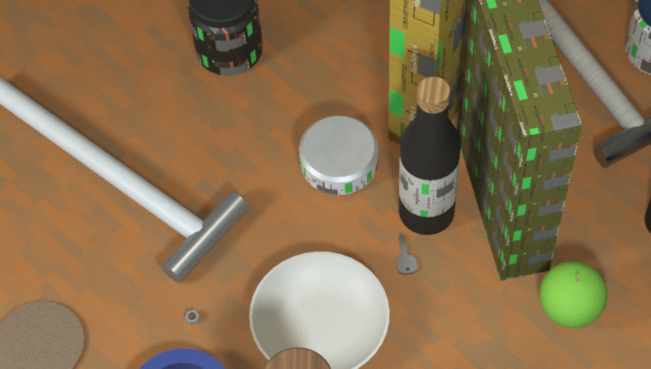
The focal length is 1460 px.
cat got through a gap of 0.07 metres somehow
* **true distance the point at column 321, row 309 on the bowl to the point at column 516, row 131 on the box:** 0.32 metres
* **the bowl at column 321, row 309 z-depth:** 1.5 metres
